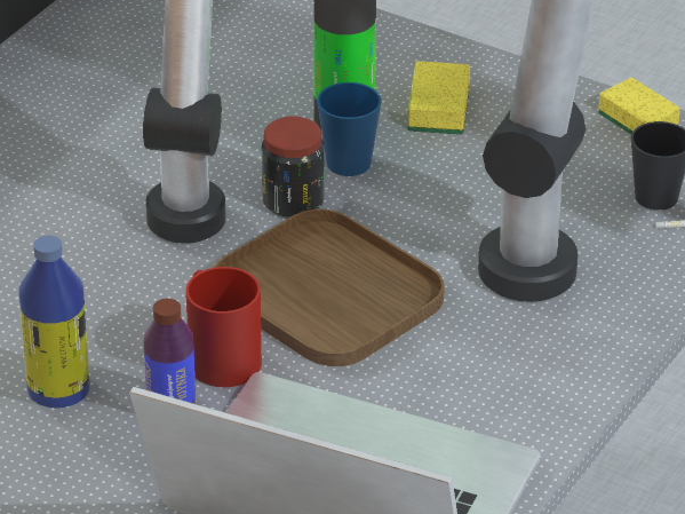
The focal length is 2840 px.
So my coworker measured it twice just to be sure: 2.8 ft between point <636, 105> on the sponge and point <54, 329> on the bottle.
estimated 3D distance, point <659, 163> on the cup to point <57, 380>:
2.5 ft
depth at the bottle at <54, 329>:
9.9 ft
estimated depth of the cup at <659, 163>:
10.8 ft
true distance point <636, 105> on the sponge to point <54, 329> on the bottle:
2.8 ft
